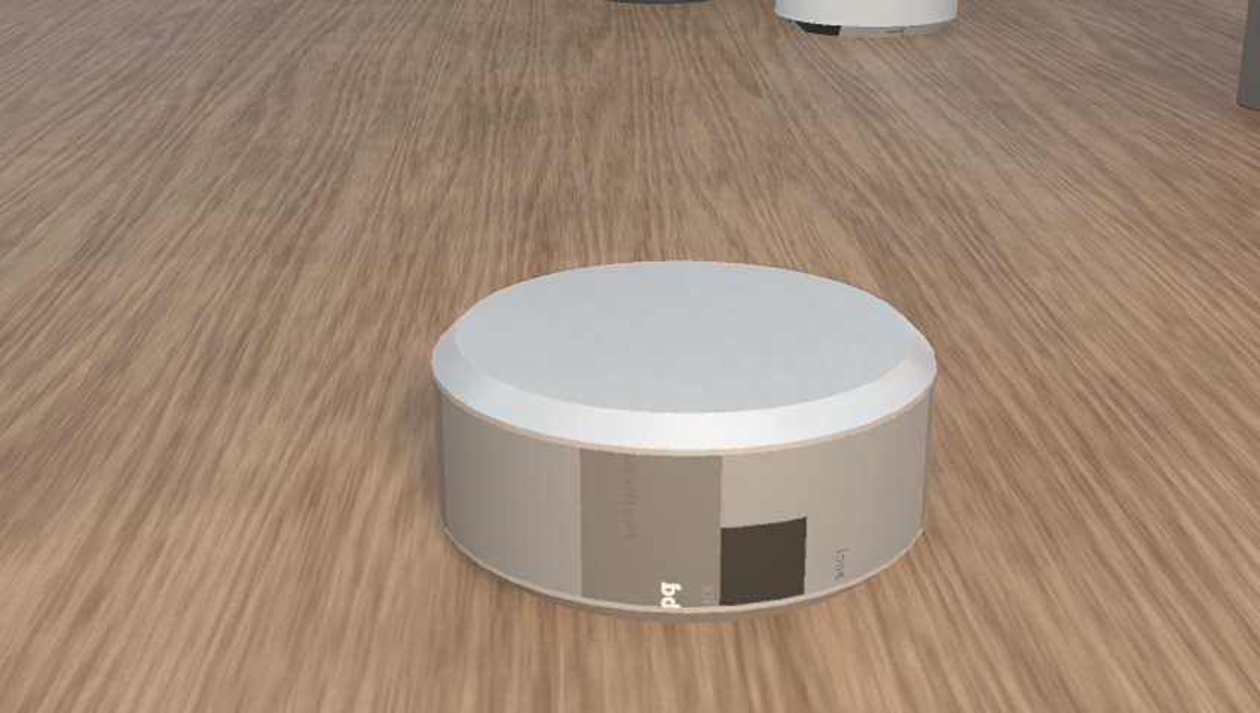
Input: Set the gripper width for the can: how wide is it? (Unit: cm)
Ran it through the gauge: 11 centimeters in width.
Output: 11 cm
